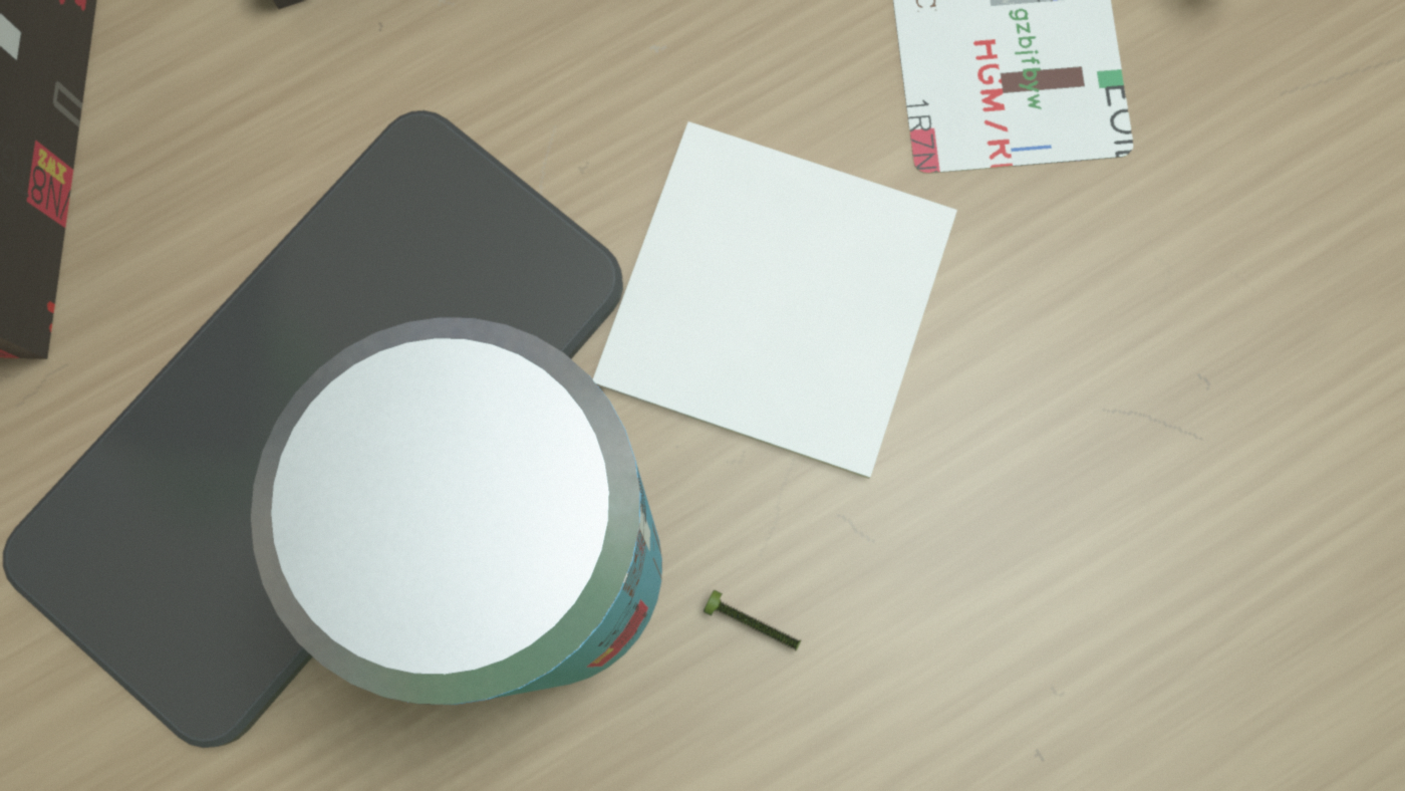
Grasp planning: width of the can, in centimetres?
about 5.3 cm
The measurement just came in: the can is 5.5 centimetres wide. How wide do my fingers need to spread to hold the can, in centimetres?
5.5 cm
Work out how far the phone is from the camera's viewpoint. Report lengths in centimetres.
about 32.5 cm
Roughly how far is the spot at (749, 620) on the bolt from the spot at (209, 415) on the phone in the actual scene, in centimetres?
about 13.7 cm
